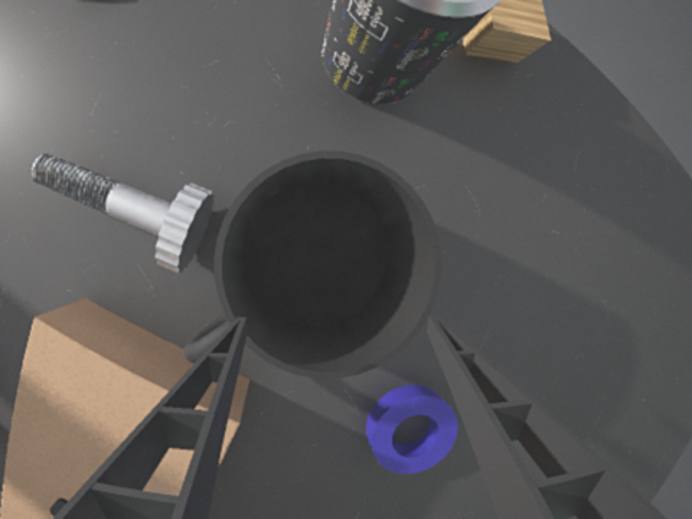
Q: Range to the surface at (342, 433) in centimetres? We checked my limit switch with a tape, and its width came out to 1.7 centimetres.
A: 25.6
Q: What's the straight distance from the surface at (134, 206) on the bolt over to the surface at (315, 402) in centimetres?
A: 16.1
